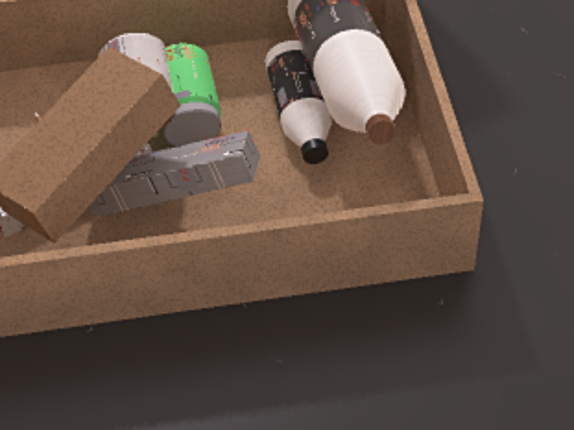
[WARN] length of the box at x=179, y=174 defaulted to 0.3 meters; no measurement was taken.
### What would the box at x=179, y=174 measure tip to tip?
0.18 meters

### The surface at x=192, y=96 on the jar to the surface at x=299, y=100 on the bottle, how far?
0.12 meters

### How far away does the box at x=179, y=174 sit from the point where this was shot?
2.47 meters

